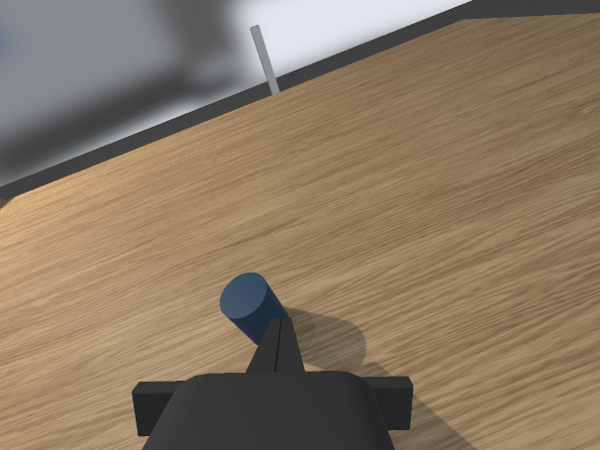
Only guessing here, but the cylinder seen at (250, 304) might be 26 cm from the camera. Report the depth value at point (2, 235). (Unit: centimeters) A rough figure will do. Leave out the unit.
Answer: 54
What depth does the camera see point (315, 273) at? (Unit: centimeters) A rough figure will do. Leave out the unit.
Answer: 23
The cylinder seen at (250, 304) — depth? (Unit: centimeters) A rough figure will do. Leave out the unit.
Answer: 16
